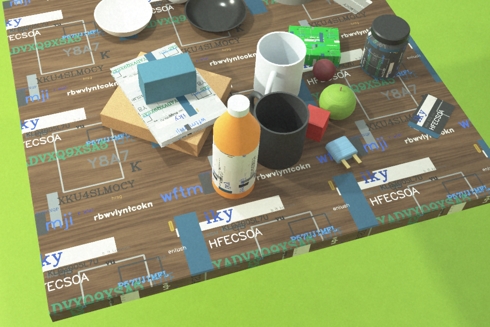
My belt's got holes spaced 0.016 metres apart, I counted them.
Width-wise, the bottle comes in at 0.064 metres.
